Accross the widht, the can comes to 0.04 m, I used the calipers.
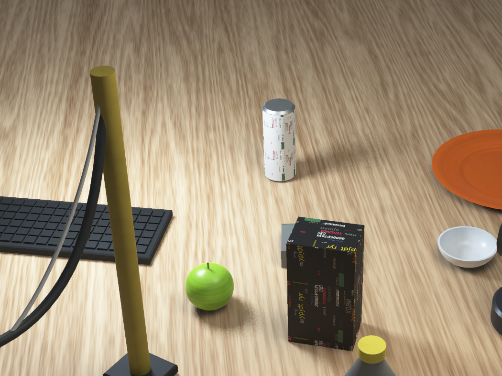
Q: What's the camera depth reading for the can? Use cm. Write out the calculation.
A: True size ≈ 4.0 cm (from the question)
Endpoints: (263, 140), (295, 140)
Size in pixels = 295 − 263 = 32 px
Focal length ≈ 1010 px
Depth = focal length × true size / size in pixels = 1010 × 4.0 / 32 = 126.2 cm
